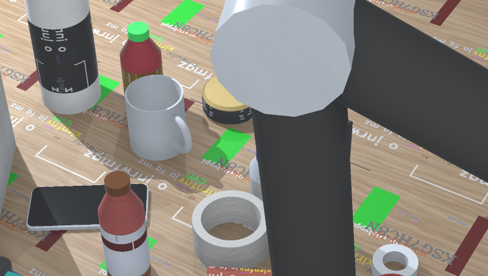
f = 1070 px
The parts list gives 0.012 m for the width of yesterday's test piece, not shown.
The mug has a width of 0.08 m.
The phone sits 1.42 m from the camera.
